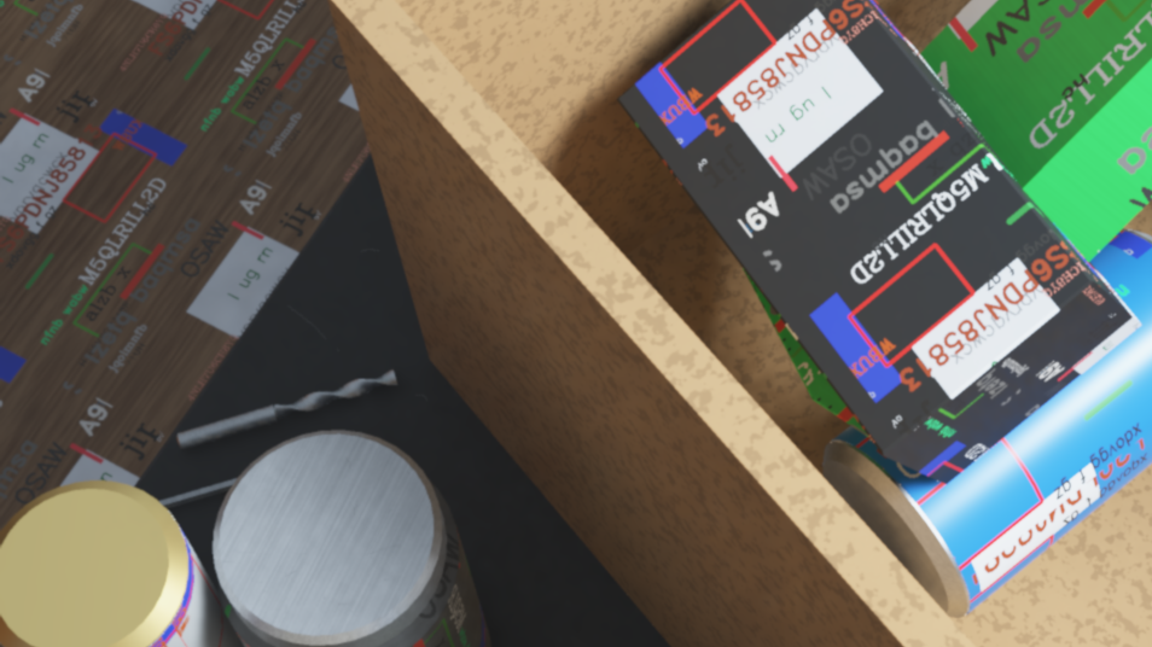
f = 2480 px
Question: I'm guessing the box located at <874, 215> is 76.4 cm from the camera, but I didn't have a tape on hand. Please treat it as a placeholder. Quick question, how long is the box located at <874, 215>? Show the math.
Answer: Distance from the camera ≈ 70.6 cm
Endpoints: (708, 20), (1031, 413)
Size in the image = √((1031 − 708)² + (413 − 20)²) = 509 px
Real size = distance from the camera × size in the image / focal length = 70.6 × 509 / 2480 = 14.5 cm
